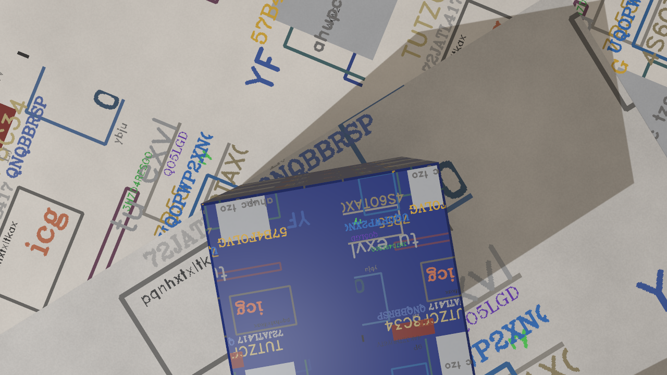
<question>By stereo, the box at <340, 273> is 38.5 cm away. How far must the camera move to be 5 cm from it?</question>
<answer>Going by the figure you gave, it's 33.5 cm.</answer>
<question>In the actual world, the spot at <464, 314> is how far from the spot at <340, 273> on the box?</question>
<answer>I get 3.9 cm.</answer>
